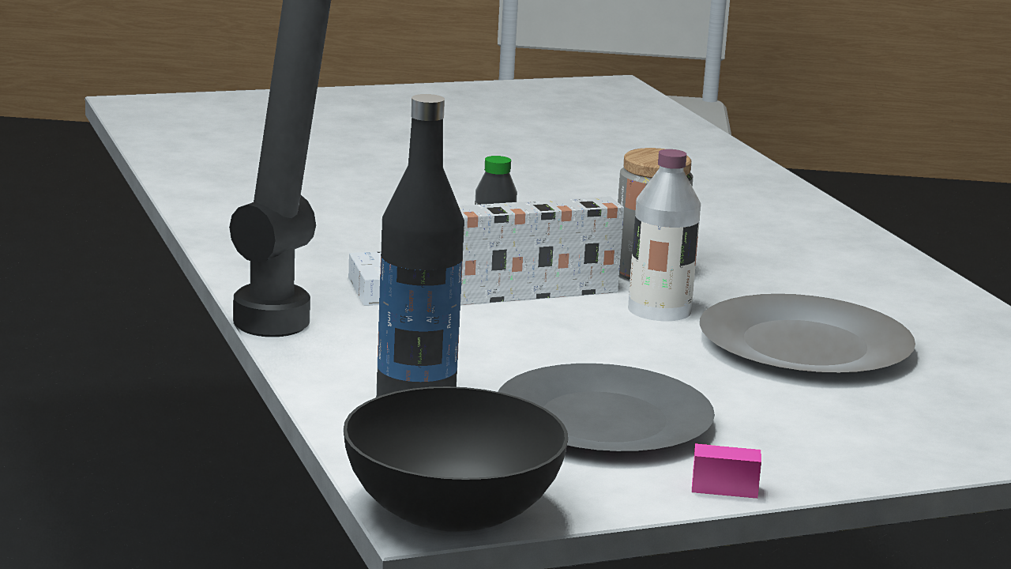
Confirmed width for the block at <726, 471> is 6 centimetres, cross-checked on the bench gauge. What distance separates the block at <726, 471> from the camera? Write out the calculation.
True size = 6.0 cm (as stated)
Edge pixels: (693, 468), (759, 474)
Size in the image = √((759 - 693)² + (474 - 468)²) = 66 px
Focal length ≈ 2010 px
Depth = focal length · true size / size in the image = 2010 · 6.0 / 66 = 182.7 cm
